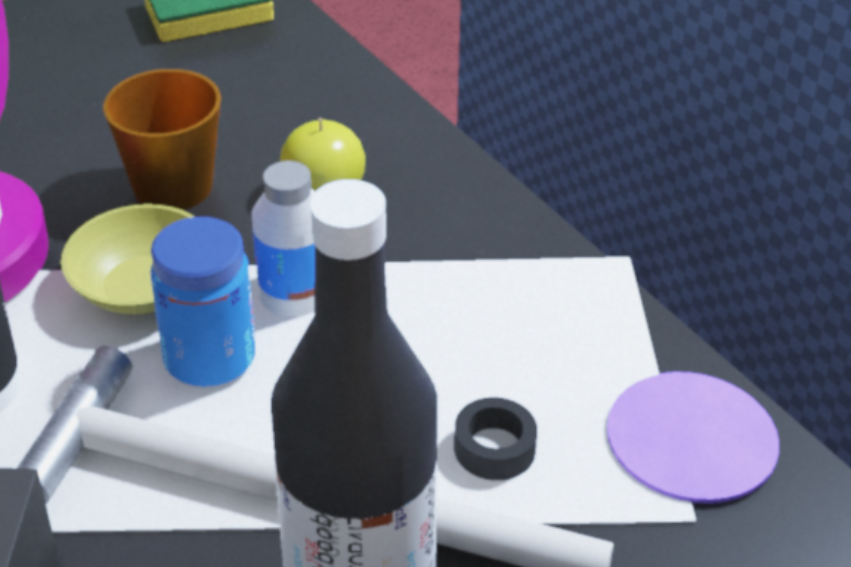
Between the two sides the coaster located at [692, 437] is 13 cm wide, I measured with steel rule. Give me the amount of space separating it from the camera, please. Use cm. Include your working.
Actual size: about 13.0 cm (as stated)
Opposite edges: (607, 420), (775, 454)
Size in the image = sqrt((775 - 607)^2 + (454 - 420)^2) = 171 px
Focal length: about 1420 px
Depth = focal length * actual size / size in the image = 1420 * 13.0 / 171 = 108.0 cm
